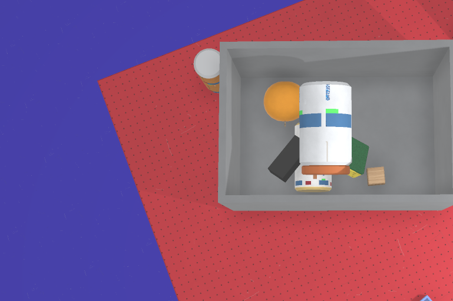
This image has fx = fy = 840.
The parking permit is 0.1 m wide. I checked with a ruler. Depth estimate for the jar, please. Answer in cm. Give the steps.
True size ≈ 8.5 cm
Opposite edges: (299, 127), (351, 127)
Apparent size = 351 - 299 = 52 px
Distance = focal length × true size / apparent size = 840 × 8.5 / 52 = 137.3 cm
